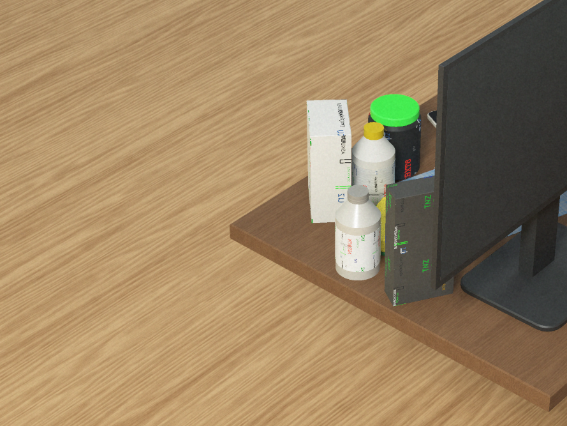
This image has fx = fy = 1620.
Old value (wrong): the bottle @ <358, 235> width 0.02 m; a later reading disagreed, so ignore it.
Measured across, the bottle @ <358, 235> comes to 0.06 m.
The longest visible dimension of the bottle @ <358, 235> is 0.14 m.
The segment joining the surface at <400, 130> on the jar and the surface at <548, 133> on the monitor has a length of 0.37 m.
